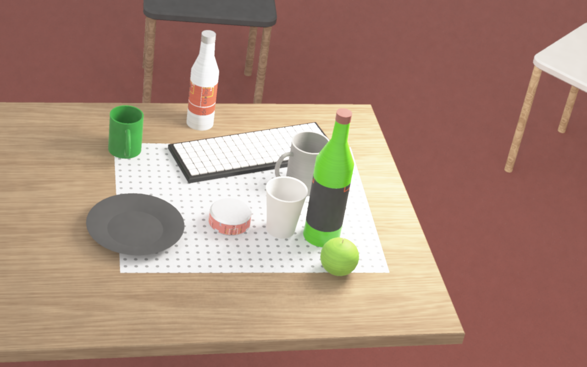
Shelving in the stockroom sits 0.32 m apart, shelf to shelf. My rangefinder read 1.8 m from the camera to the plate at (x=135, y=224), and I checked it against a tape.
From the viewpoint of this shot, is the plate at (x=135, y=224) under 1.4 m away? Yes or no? No.
